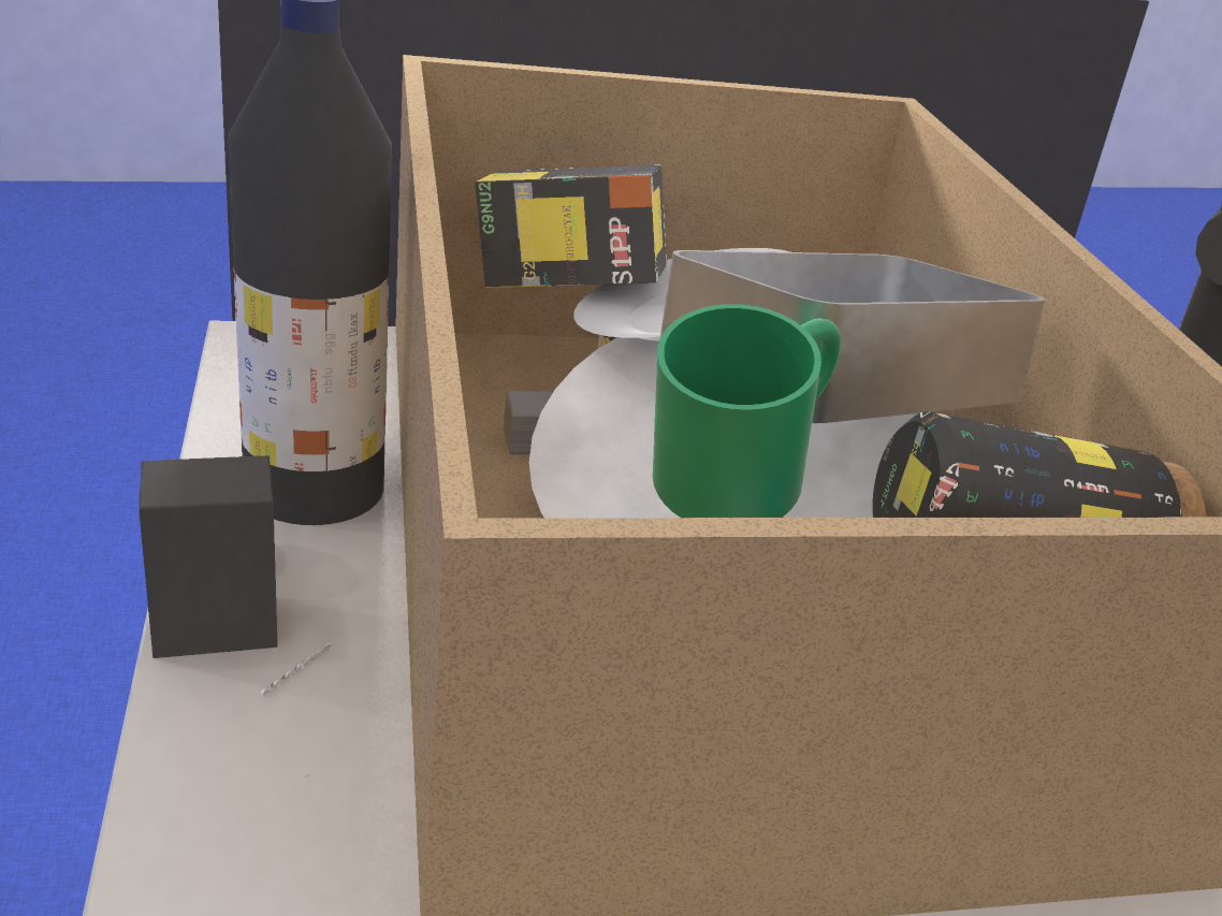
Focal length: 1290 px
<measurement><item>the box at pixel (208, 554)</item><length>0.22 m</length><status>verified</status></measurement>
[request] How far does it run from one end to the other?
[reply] 0.22 m
